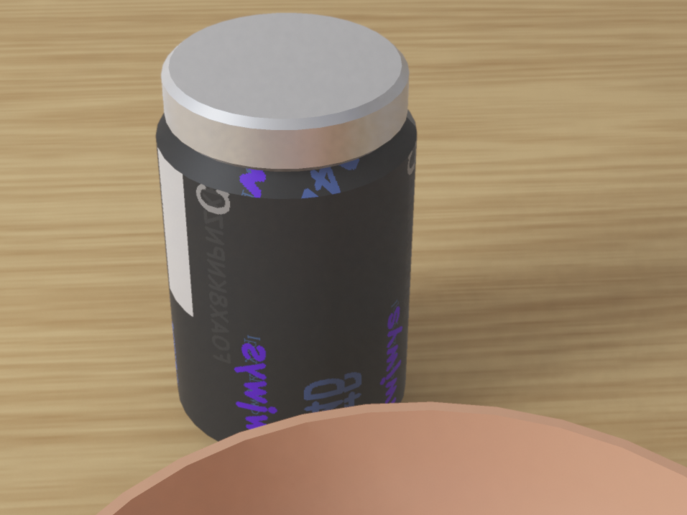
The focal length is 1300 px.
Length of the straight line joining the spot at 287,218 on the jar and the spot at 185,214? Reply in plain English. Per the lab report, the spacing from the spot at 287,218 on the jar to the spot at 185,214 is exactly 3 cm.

I get 3 cm.

